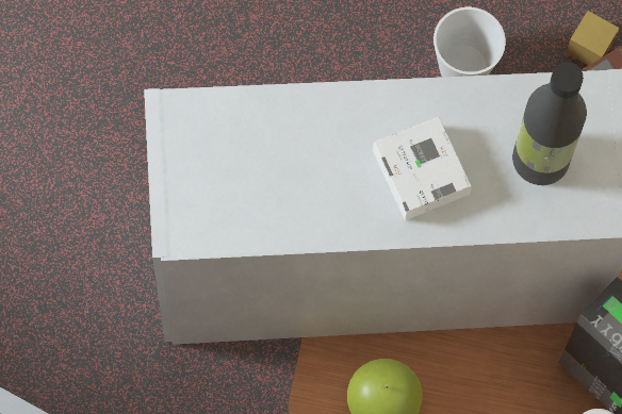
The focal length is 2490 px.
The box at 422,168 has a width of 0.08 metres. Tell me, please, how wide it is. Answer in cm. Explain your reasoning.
True size = 8.0 cm (from the question)
No estimate is needed, so the answer is 8.0 cm.
